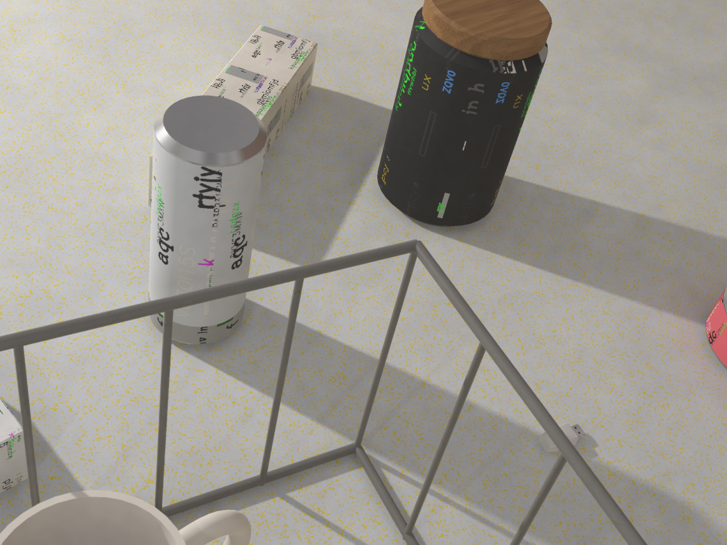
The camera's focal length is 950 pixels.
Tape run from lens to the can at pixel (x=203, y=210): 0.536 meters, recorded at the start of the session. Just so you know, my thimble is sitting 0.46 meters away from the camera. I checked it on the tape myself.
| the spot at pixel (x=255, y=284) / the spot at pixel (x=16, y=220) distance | 0.319 meters |
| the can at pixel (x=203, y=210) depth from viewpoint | 0.536 meters |
